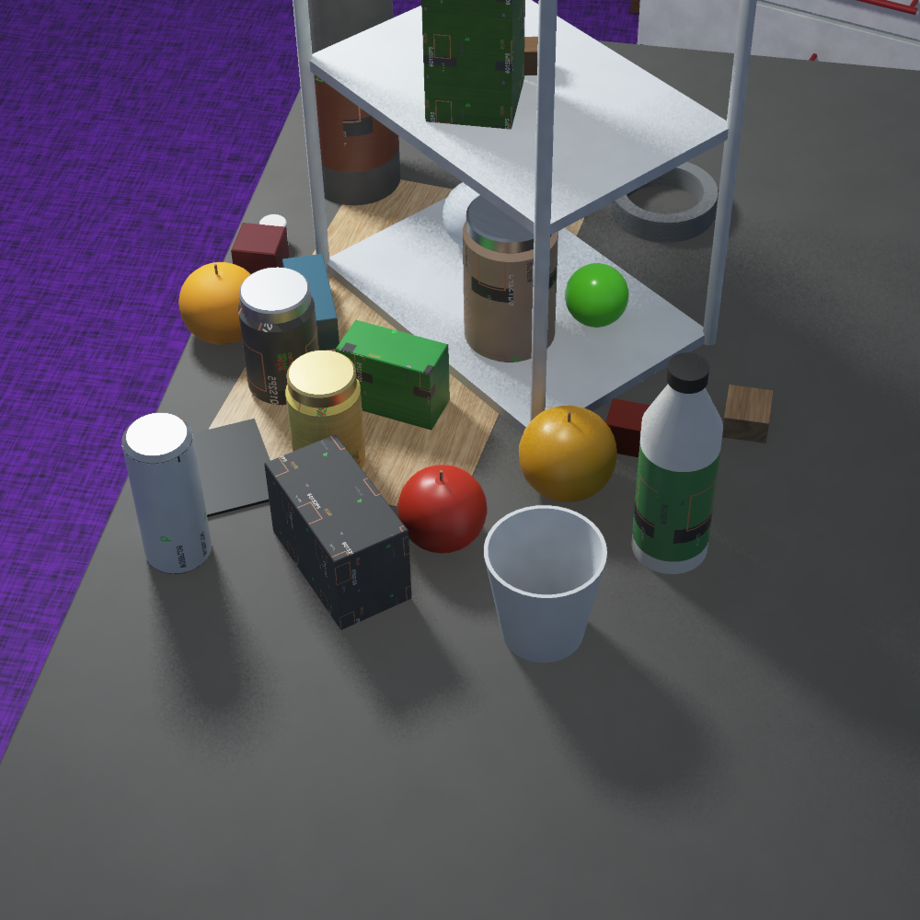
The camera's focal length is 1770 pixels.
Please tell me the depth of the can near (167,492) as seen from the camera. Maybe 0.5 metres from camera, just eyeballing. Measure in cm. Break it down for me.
Physical size ≈ 5.2 cm
Edges: (134, 500), (201, 486)
Size in the image = sqrt((201 - 134)^2 + (500 - 486)^2) = 68 px
Depth = focal length * physical size / size in the image = 1770 * 5.2 / 68 = 135.4 cm
